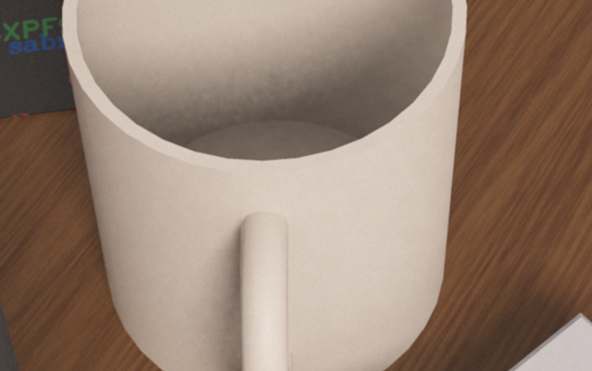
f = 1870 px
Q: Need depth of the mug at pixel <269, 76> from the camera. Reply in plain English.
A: Looks like 49.1 cm.
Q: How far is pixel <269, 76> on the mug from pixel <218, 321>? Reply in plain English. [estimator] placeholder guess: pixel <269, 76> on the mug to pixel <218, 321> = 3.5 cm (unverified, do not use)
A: 8.5 cm
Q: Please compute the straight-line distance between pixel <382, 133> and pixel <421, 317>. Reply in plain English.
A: About 9.3 cm apart.
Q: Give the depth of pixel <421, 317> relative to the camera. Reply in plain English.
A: 46.6 cm.
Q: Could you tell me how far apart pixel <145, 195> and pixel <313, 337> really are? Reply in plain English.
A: They're about 6.1 cm apart.
